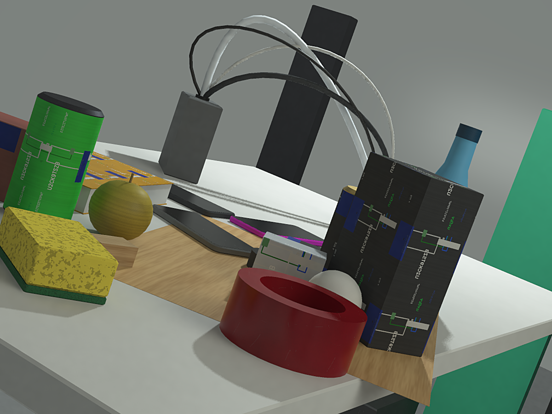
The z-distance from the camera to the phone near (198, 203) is 126.3 cm.
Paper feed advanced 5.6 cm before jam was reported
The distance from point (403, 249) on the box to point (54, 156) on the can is 33.7 cm.
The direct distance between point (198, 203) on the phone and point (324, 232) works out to 27.7 cm.
